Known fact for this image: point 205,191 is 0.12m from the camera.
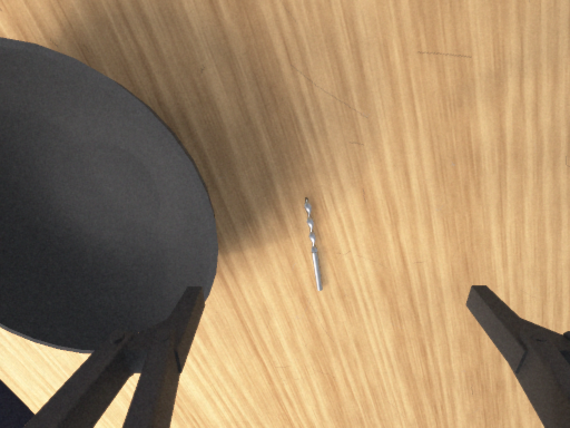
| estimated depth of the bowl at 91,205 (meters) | 0.173 |
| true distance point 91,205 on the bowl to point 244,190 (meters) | 0.085 |
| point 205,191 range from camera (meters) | 0.12 |
